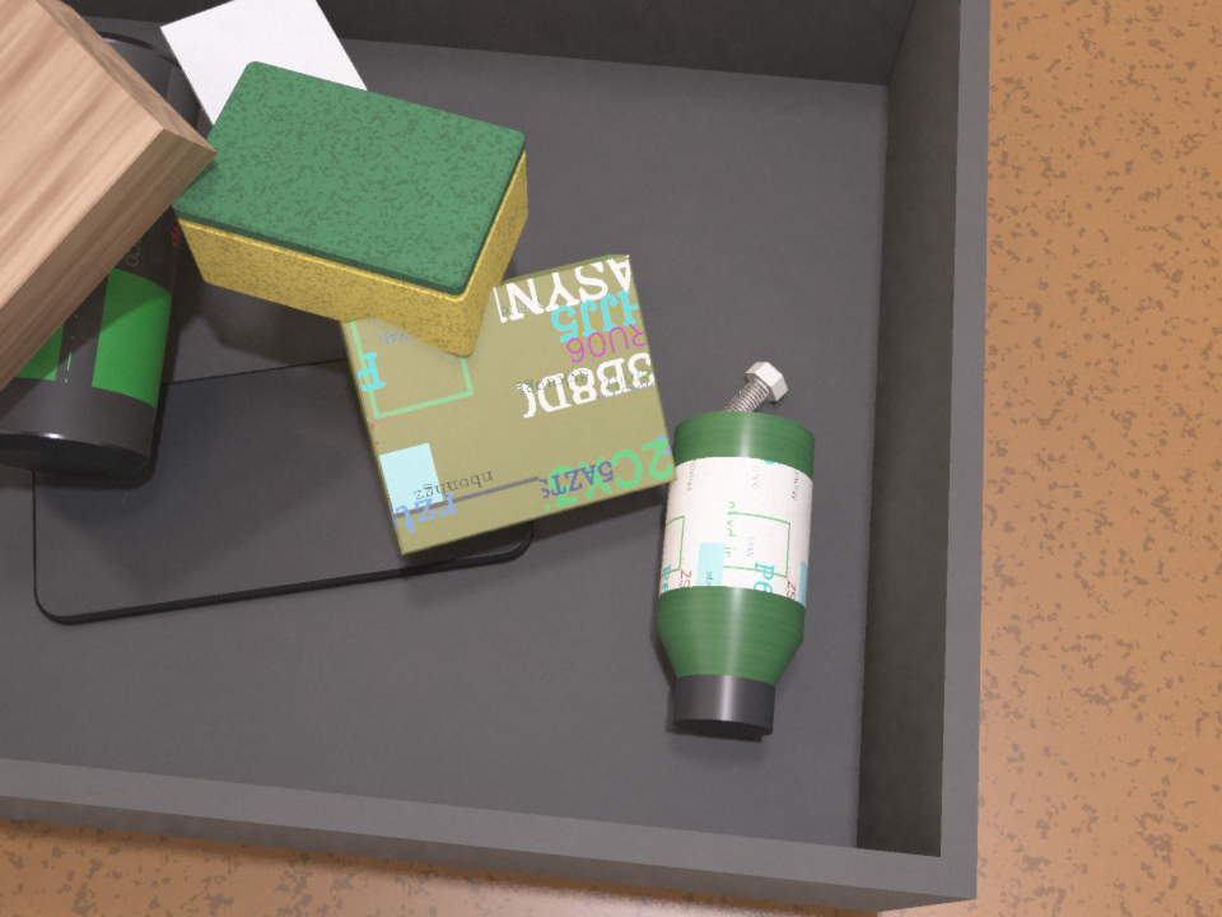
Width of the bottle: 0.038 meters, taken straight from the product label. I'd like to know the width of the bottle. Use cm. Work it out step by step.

Physical size: about 3.8 cm (your figure)
There's nothing to calculate: the width is 3.8 cm.
